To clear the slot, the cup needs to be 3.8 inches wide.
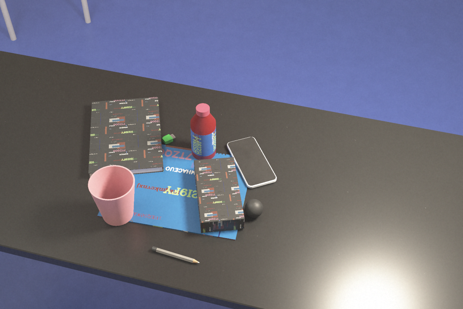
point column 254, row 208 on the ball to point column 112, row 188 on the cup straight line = 11.8 inches
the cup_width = 3.5 inches
